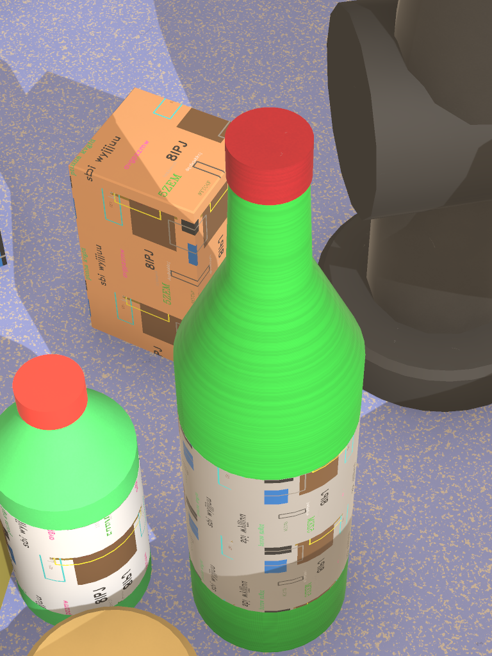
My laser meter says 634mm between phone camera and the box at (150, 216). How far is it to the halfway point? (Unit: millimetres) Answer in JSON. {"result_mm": 317}
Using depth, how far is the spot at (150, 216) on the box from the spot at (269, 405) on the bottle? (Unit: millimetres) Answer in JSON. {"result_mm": 173}
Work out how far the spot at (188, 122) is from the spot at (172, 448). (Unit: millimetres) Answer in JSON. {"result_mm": 148}
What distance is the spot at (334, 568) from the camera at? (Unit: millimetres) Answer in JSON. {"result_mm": 584}
